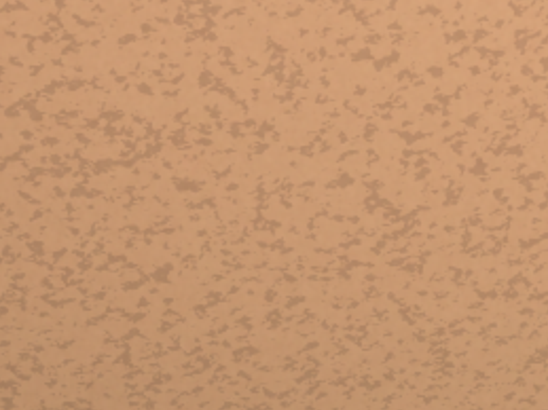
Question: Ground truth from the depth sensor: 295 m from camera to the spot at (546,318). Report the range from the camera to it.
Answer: That 295 m doesn't fit this picture. I'd estimate 295 mm.

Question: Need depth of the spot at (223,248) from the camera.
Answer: It's roughly 267 mm from the lens.

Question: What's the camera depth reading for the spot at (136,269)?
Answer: 269 mm from the camera.

